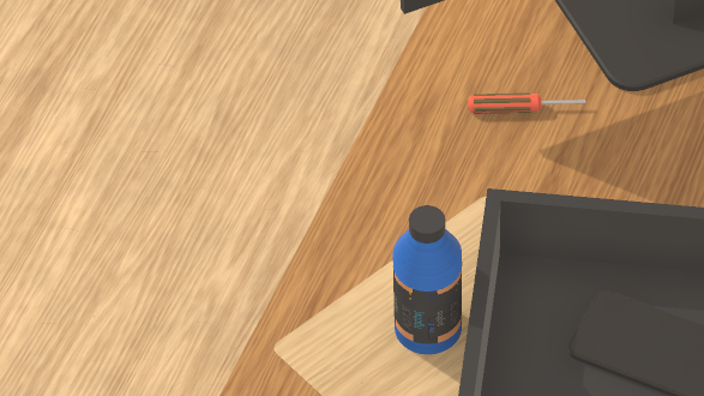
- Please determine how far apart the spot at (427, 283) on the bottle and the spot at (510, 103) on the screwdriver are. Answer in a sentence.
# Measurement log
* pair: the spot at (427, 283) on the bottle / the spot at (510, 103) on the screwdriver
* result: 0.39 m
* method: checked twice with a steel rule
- I get 0.39 m.
